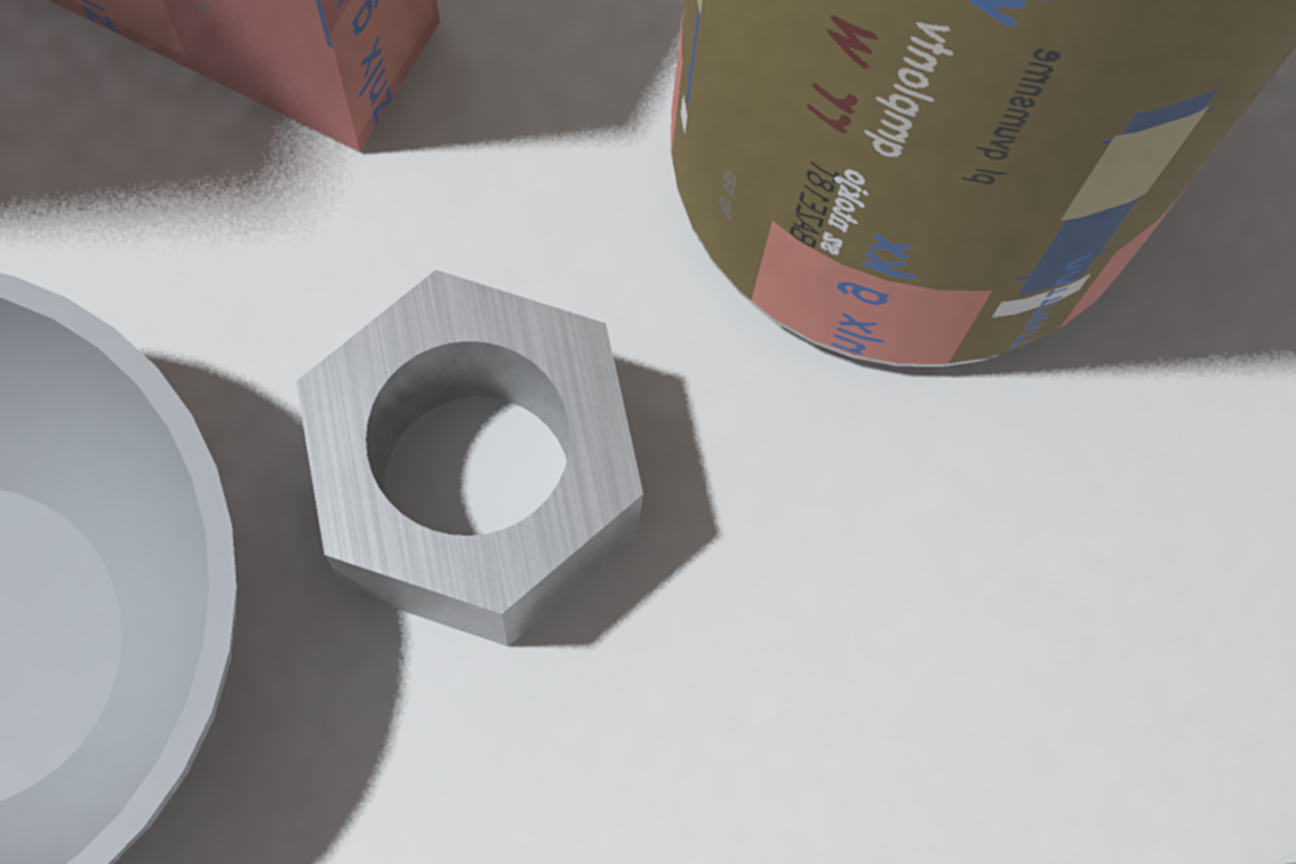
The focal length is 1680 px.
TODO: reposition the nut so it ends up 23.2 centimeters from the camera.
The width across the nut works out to 3.8 centimeters.
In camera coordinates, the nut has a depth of 21.2 centimeters.
